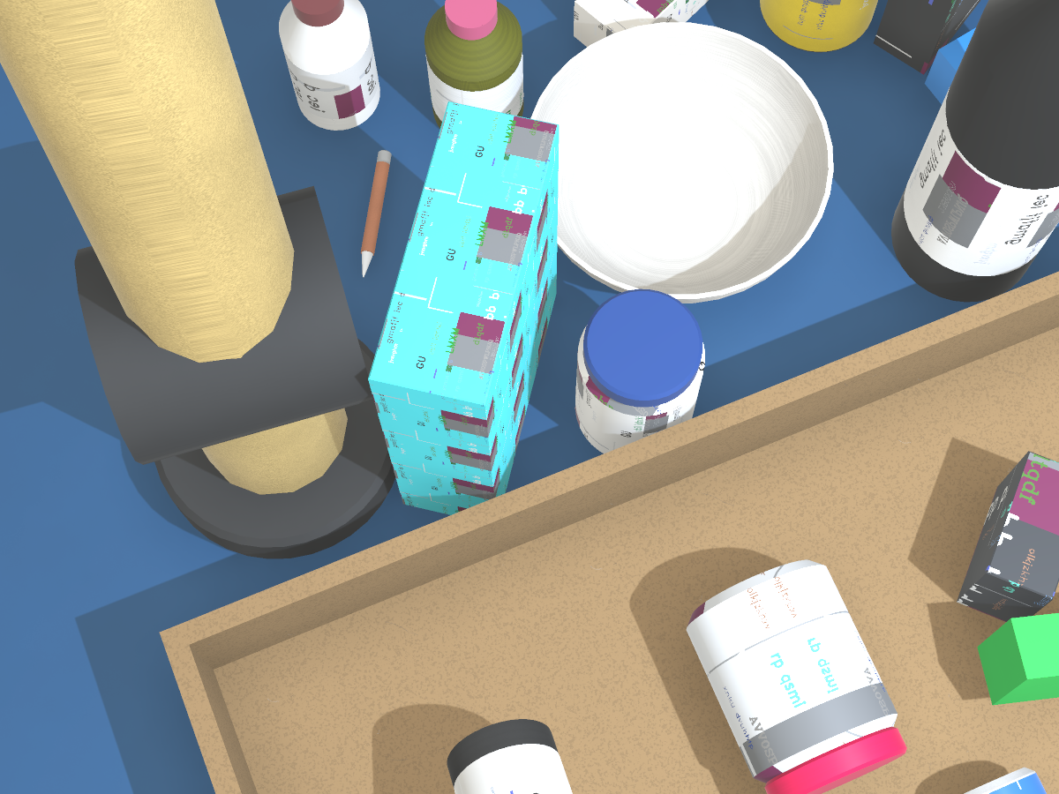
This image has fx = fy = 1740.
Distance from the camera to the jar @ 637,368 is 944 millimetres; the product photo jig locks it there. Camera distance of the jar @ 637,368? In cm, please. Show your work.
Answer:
Distance from the camera ~ 94.4 cm (as stated)
So the depth is 94.4 cm.
